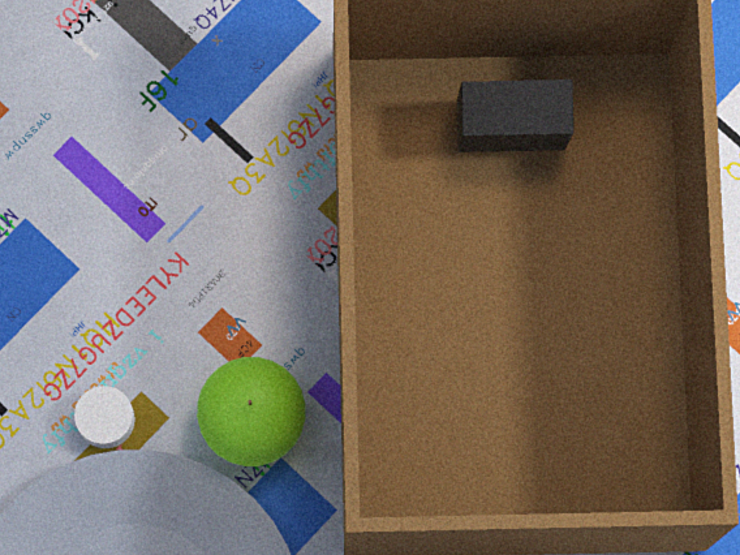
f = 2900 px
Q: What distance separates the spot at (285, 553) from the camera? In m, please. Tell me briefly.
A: Looks like 2.06 metres.
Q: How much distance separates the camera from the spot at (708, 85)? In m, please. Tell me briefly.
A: About 1.98 metres.
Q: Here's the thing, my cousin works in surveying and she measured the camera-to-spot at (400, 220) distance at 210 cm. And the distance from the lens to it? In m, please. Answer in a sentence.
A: That's 2.1 metres.
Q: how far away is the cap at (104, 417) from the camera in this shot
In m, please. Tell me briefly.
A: 2.05 metres.
